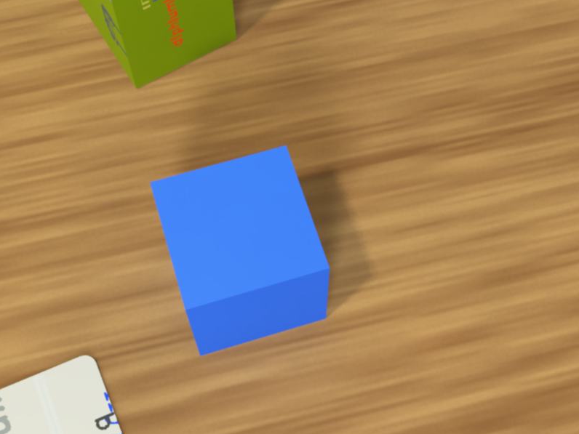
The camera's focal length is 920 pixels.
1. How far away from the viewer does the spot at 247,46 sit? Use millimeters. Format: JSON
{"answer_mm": 288}
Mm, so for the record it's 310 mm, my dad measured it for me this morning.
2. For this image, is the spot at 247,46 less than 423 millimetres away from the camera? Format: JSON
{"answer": true}
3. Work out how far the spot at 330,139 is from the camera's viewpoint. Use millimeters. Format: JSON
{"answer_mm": 294}
